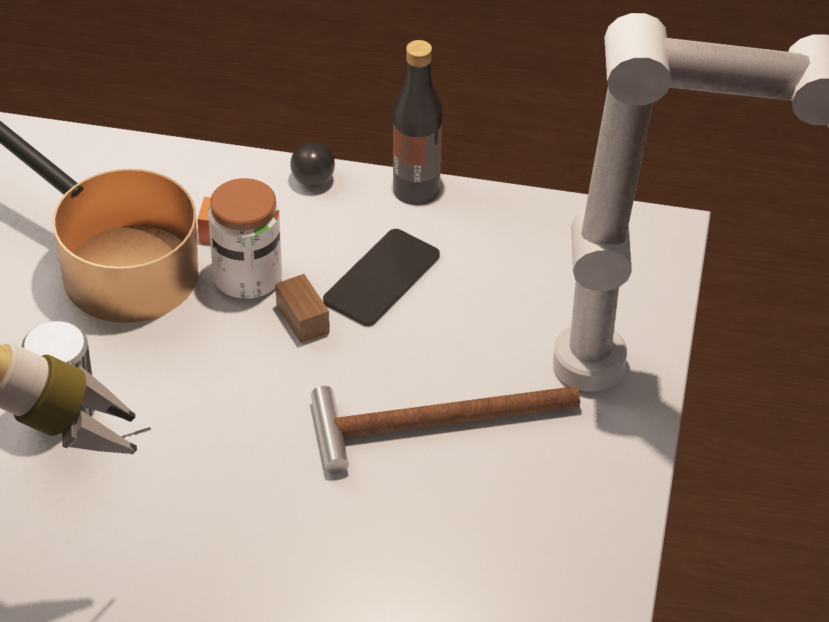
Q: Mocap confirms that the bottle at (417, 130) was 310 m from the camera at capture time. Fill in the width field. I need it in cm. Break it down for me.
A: 310 m can't be right, so I'll go by the picture.
Distance from the camera ≈ 273.6 cm
Edge pixels: (393, 122), (441, 122)
Span in the image = 441 - 393 = 48 px
Focal length ≈ 2240 px
Physical span = distance from the camera · span in the image / focal length = 273.6 · 48 / 2240 = 5.9 cm
